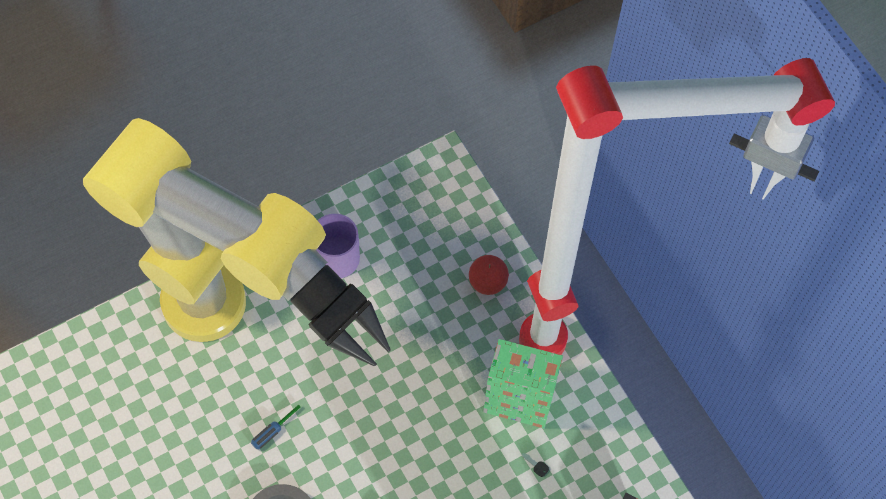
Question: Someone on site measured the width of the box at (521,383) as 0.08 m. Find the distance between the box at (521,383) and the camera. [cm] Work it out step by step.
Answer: Real size = 8.0 cm (as stated)
Edges: (488, 374), (553, 392)
Size in pixels = √((553 − 488)² + (392 − 374)²) = 67 px
Focal length ≈ 1530 px
Distance = focal length × real size ÷ size in pixels = 1530 × 8.0 ÷ 67 = 182.7 cm
